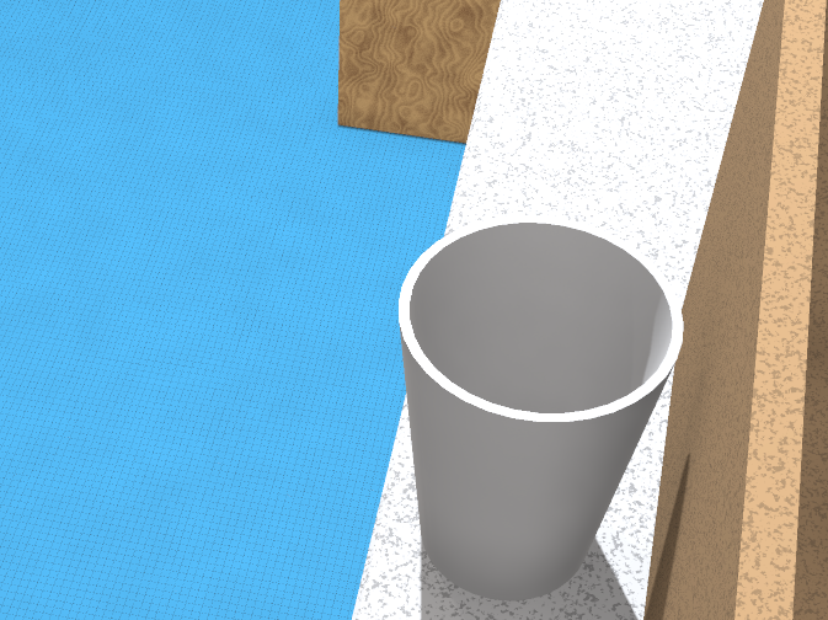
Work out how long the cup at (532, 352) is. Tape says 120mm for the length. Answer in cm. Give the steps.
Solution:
Physical size = 12.0 cm (from the question)
There's nothing to calculate: the length is 12.0 cm.
